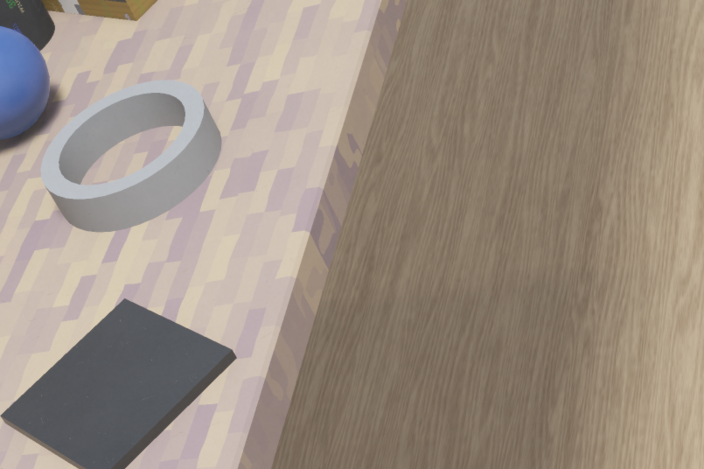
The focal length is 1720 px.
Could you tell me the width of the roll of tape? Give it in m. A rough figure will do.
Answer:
0.1
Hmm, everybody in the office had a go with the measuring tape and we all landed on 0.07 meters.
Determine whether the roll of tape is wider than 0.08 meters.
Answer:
No
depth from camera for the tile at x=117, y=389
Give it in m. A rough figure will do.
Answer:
0.59
